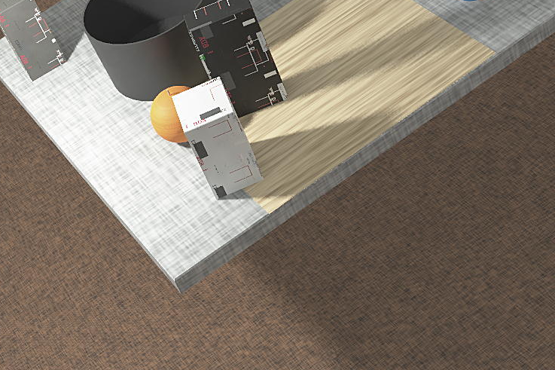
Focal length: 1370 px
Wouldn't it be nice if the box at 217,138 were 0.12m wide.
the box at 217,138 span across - 0.07m
